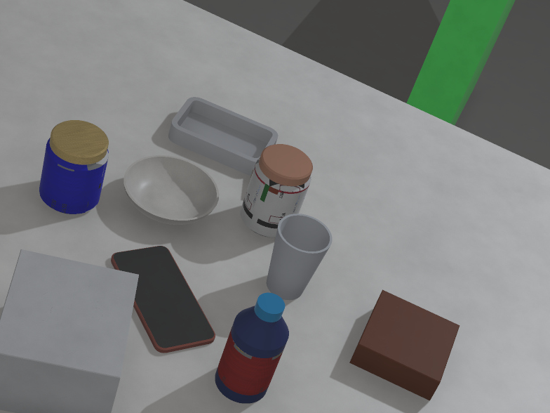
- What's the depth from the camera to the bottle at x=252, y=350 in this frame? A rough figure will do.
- 1.16 m
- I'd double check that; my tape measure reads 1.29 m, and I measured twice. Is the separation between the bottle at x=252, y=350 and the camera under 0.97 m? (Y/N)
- N
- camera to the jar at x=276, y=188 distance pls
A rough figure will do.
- 1.52 m
